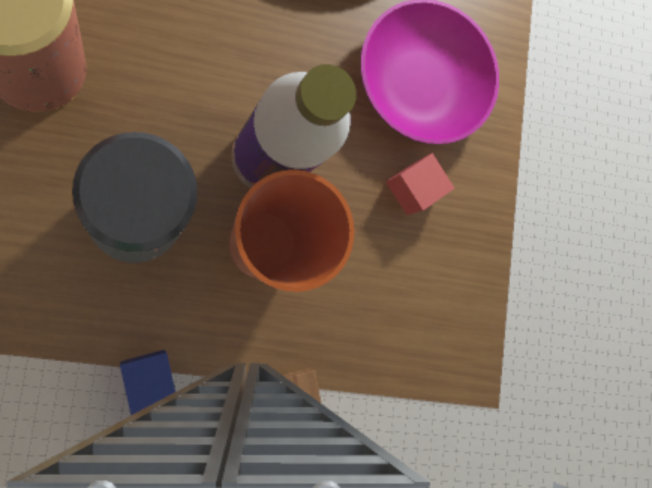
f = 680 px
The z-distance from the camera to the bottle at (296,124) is 15 inches.
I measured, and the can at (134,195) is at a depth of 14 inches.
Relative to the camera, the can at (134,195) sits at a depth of 14 inches.
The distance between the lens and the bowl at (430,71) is 21 inches.
